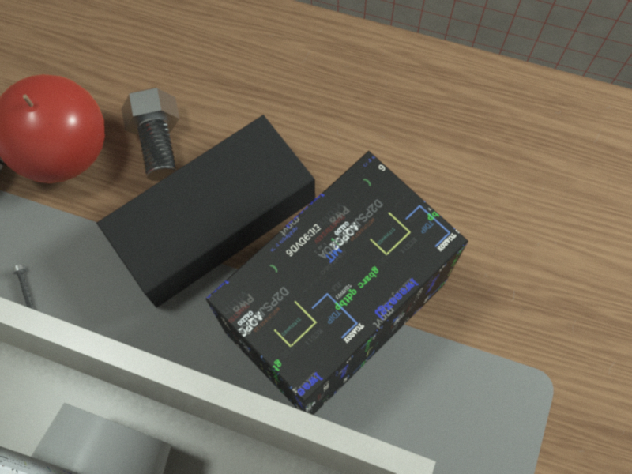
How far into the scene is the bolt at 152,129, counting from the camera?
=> 49.3 centimetres
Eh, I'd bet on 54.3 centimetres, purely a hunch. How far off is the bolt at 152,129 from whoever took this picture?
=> 49.3 centimetres
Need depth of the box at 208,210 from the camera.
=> 46 centimetres
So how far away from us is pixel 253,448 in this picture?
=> 44.6 centimetres
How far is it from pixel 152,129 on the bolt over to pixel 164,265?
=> 9.7 centimetres
